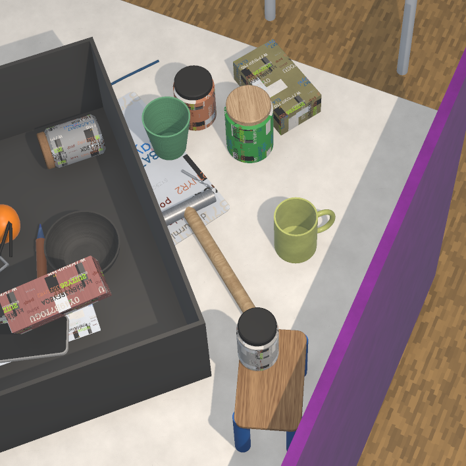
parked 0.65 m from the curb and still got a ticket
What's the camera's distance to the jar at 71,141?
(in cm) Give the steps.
Real size ≈ 11.4 cm
Endpoints: (41, 151), (101, 132)
Size in pixels = √((101 - 41)² + (151 - 132)²) = 63 px
Focal length ≈ 1370 px
Depth = focal length · real size / size in pixels = 1370 · 11.4 / 63 = 247.9 cm
